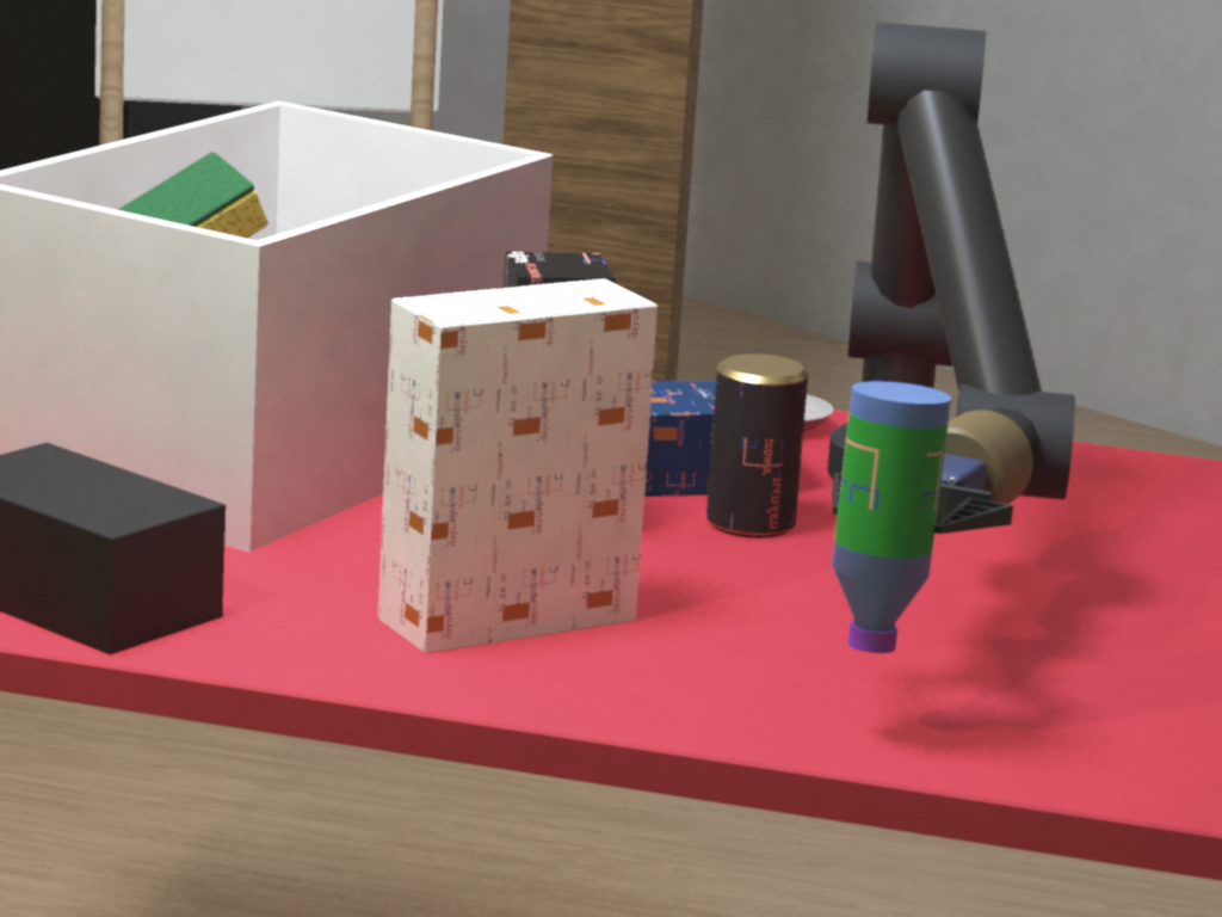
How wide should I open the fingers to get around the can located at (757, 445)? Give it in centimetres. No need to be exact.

7

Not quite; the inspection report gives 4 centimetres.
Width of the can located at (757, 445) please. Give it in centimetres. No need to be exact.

4

